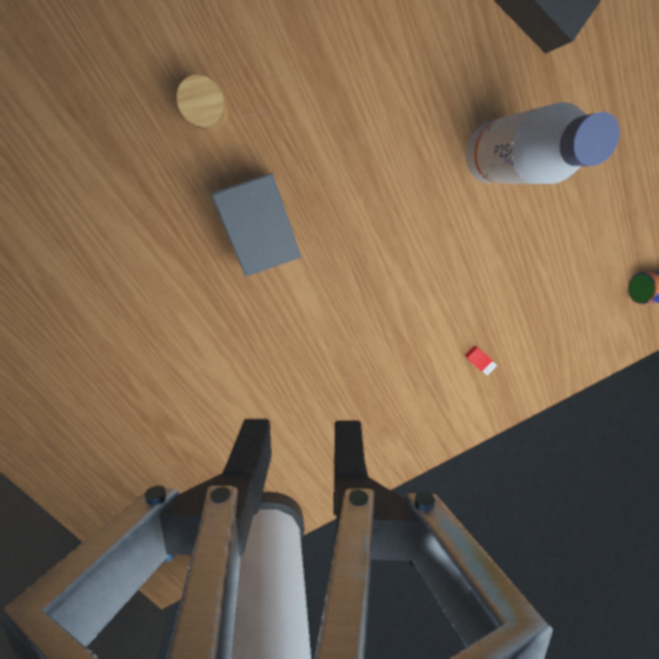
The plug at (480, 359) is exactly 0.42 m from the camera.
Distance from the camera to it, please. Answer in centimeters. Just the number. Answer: 42
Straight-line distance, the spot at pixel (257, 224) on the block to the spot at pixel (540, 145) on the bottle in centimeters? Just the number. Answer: 20.5
